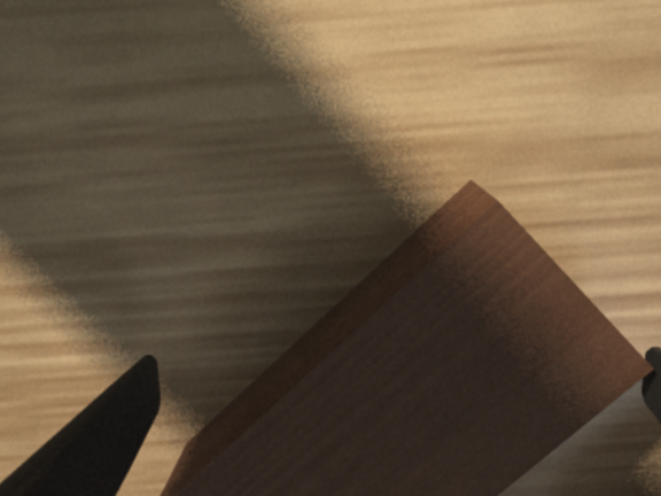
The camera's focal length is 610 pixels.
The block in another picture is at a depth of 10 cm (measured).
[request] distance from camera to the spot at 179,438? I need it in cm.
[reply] 16.3 centimeters.
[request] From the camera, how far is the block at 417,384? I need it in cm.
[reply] 12.4 centimeters.
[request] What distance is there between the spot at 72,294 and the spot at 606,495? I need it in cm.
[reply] 15 centimeters.
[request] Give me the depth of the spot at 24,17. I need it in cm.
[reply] 13.9 centimeters.
